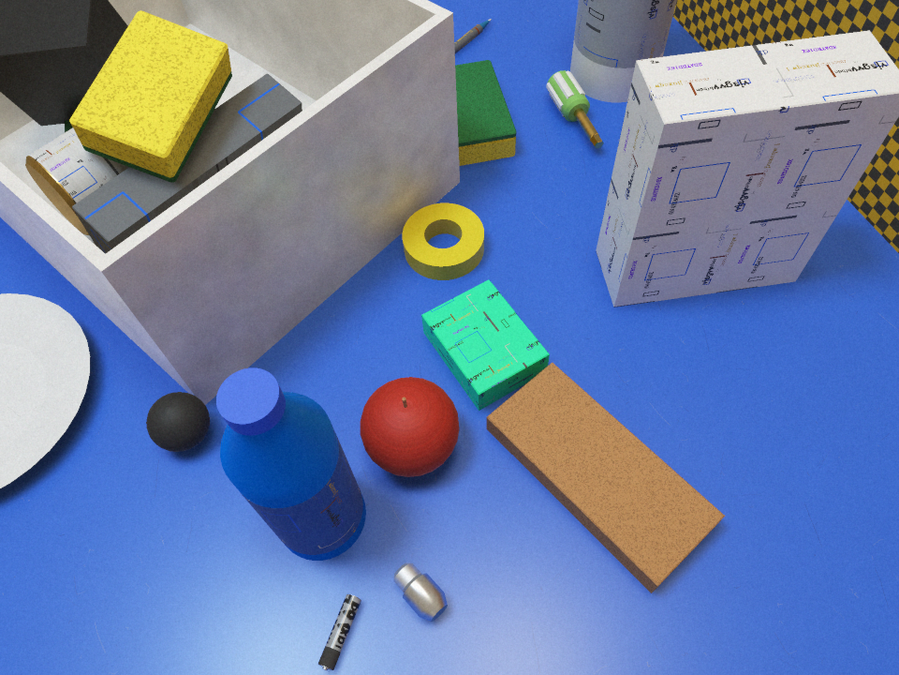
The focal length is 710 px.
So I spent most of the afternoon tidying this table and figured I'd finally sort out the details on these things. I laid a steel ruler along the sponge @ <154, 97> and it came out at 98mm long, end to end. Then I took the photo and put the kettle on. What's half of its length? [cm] 4.9 centimeters
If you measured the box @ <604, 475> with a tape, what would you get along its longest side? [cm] 13.3 centimeters
